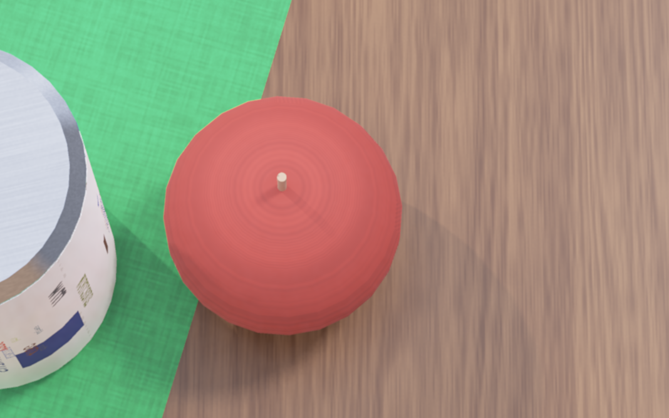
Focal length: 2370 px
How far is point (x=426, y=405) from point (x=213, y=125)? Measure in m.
Roughly 0.107 metres

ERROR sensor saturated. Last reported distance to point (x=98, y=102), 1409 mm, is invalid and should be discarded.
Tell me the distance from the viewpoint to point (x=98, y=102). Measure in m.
Roughly 0.726 metres

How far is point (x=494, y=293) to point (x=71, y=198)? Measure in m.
Roughly 0.16 metres

